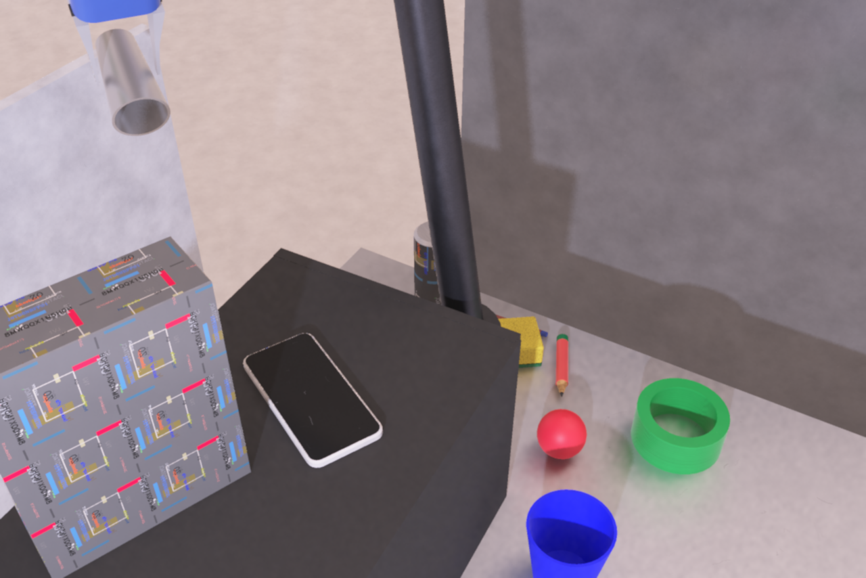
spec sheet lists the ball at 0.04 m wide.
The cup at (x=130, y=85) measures 0.04 m across.
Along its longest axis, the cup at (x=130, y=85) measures 0.09 m.
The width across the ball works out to 0.04 m.
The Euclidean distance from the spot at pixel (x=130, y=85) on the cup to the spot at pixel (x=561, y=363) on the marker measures 0.44 m.
